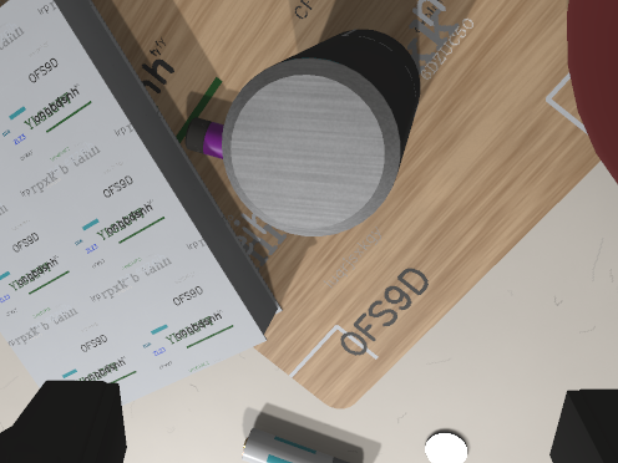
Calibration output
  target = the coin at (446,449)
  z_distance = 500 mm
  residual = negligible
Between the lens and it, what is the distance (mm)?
500 mm.
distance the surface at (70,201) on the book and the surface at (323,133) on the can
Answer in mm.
236 mm.
